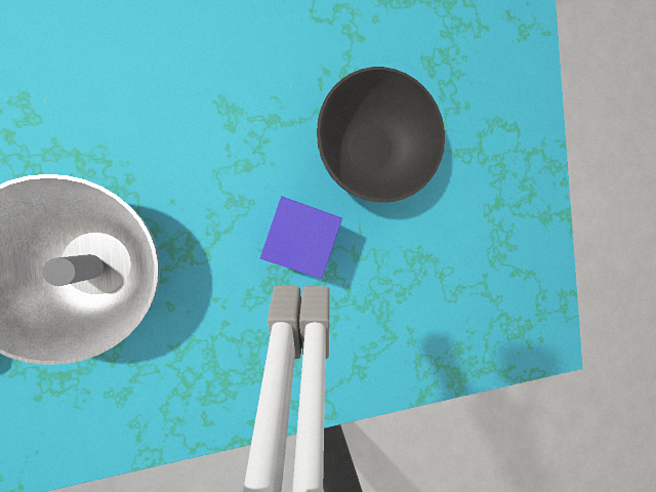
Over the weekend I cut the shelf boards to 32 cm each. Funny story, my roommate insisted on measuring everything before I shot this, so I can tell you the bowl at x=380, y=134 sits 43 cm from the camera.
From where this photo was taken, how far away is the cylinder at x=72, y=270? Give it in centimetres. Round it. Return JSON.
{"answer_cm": 32}
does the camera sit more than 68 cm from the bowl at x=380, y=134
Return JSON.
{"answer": false}
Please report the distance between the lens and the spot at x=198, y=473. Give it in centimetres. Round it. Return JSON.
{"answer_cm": 123}
